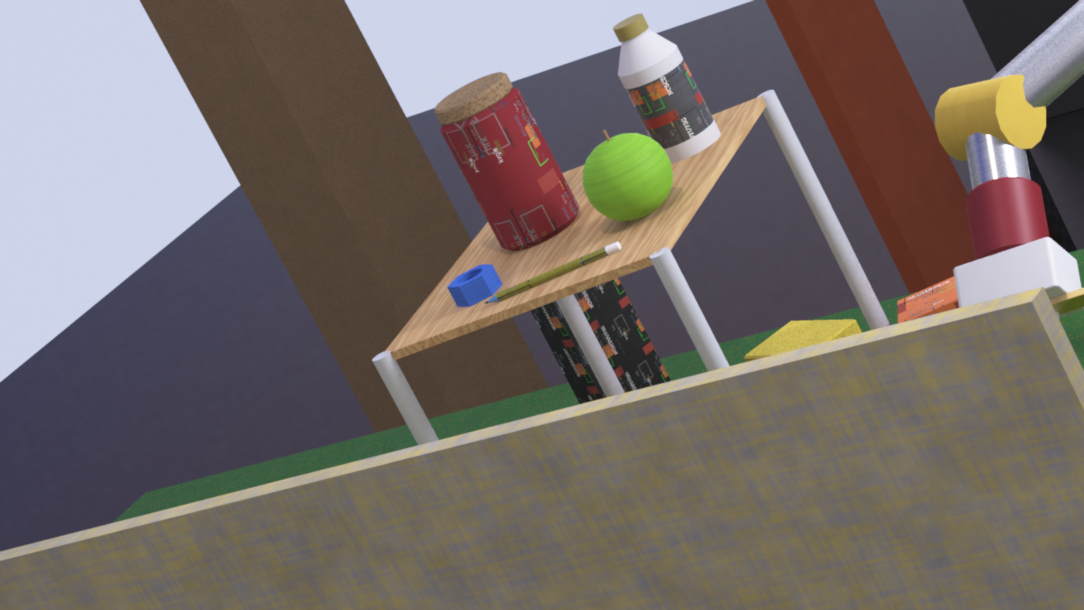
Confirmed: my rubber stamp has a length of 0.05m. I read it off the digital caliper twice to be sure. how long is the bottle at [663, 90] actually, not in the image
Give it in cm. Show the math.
Distance from the camera ≈ 301.8 cm
Opposite edges: (626, 18), (694, 154)
Apparent size = √((694 − 626)² + (154 − 18)²) = 152 px
Focal length ≈ 3360 px
Physical size = distance from the camera × apparent size / focal length = 301.8 × 152 / 3360 = 13.7 cm
